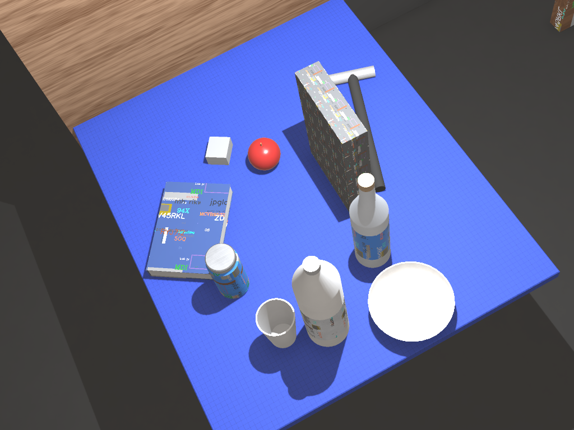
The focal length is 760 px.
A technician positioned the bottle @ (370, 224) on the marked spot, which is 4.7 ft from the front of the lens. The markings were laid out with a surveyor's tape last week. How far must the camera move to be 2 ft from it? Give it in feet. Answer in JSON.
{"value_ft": 2.7}
